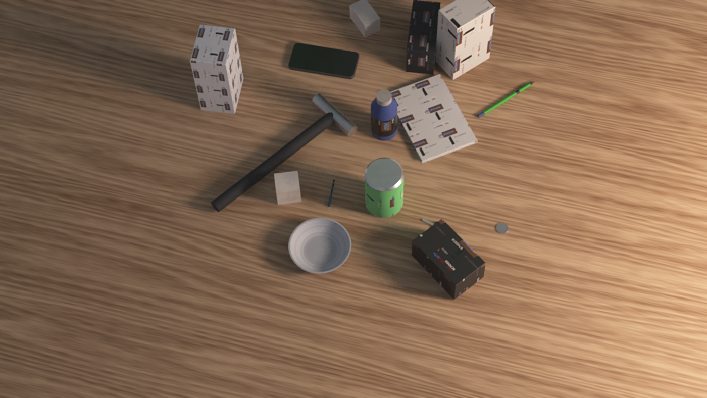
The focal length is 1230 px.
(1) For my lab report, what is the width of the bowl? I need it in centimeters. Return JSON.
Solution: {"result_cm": 12}
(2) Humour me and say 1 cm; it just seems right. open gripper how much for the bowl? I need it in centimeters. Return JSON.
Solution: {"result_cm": 12}
